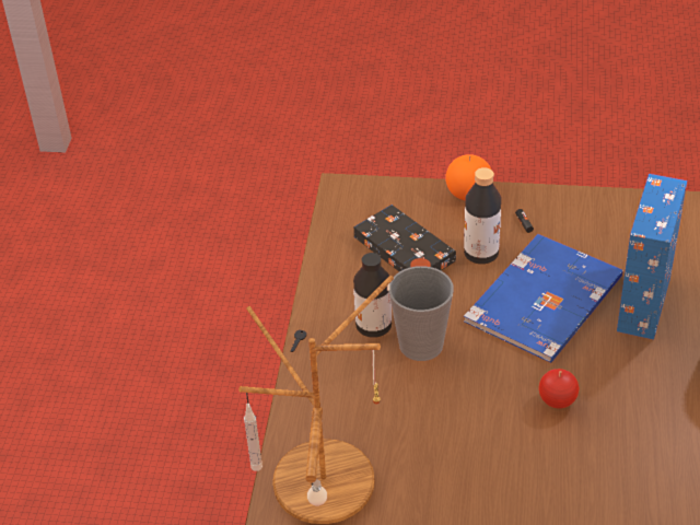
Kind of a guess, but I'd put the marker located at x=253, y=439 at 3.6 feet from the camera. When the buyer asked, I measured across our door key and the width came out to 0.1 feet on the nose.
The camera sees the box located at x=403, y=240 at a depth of 7.5 feet.
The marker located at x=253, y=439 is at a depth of 6 feet.
